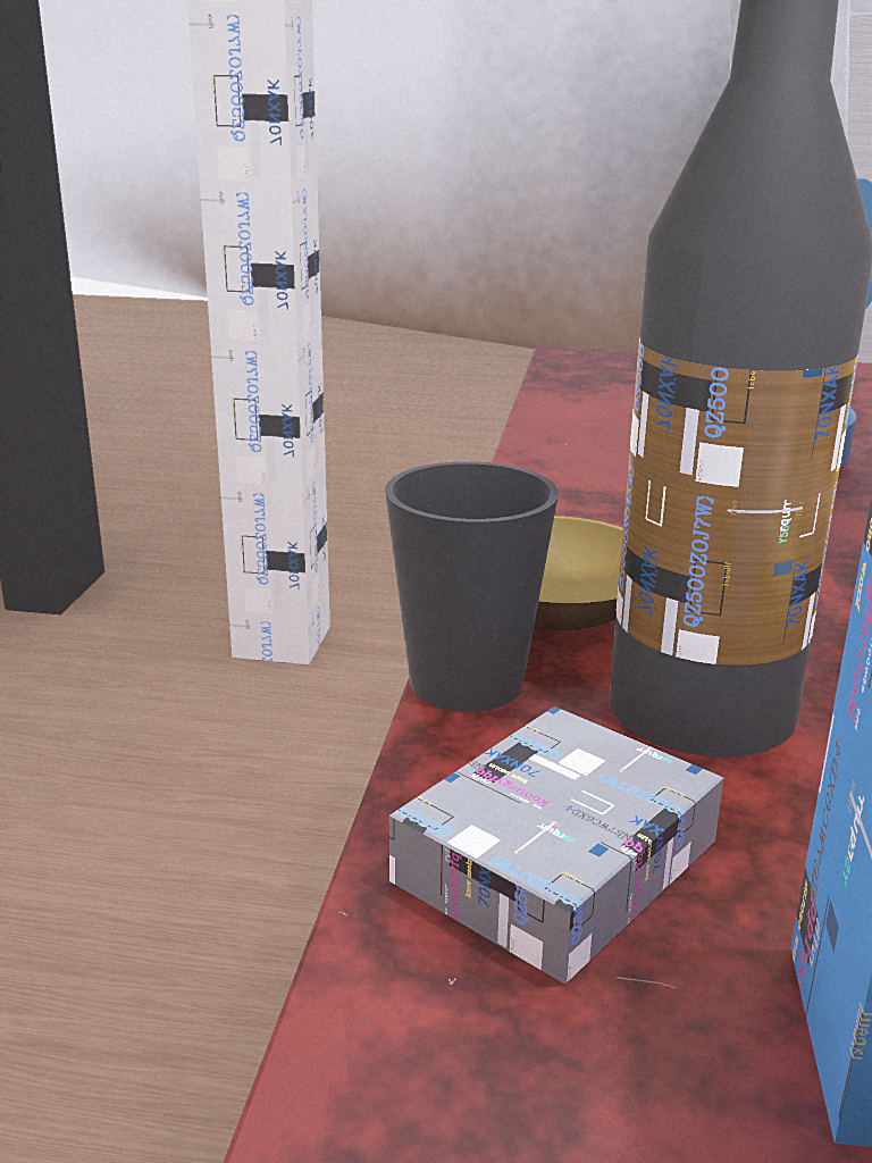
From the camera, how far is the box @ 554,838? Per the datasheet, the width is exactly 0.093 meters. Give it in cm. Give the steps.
Actual span ≈ 9.3 cm (your figure)
Endpoints: (457, 771), (661, 891)
Span in pixels = sqrt((661 - 457)^2 + (891 - 771)^2) = 237 px
Focal length ≈ 1170 px
Depth = focal length * actual span / span in pixels = 1170 * 9.3 / 237 = 45.9 cm
